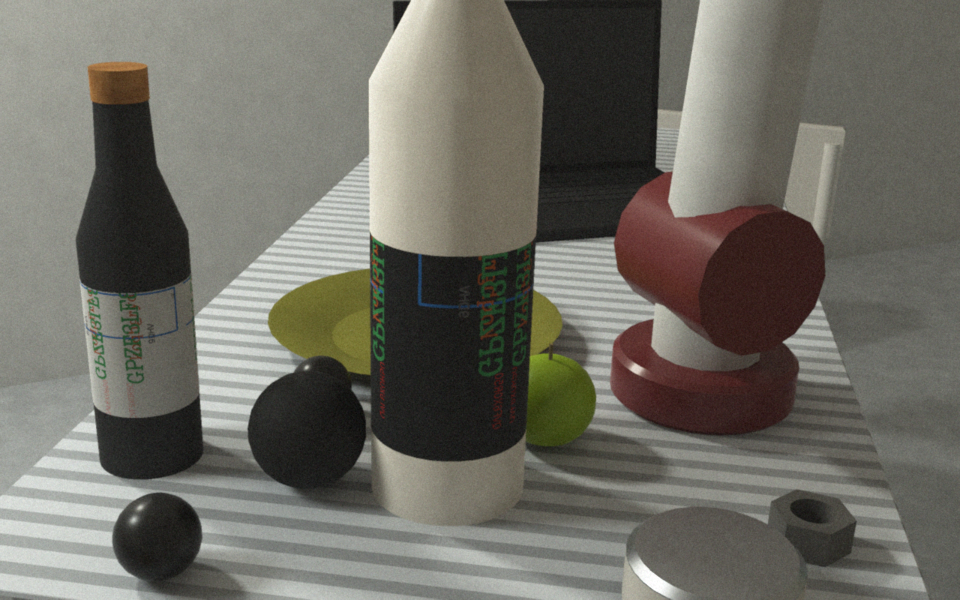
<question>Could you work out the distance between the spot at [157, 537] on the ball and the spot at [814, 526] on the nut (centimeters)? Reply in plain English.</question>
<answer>Estimated: 33.1 centimeters.</answer>
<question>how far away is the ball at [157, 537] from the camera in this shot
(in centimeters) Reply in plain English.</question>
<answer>Its depth is about 51.9 centimeters.</answer>
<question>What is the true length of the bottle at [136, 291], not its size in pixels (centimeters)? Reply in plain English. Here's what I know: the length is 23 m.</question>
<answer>It looks closer to 23.4 centimeters, so I'd double-check that 23 m.</answer>
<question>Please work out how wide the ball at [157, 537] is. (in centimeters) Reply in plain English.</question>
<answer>Around 4.2 centimeters, I'd say.</answer>
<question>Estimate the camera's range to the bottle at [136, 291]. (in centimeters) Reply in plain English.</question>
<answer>About 58.8 centimeters from the camera.</answer>
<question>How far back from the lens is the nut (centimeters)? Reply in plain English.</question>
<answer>56.8 centimeters from the camera.</answer>
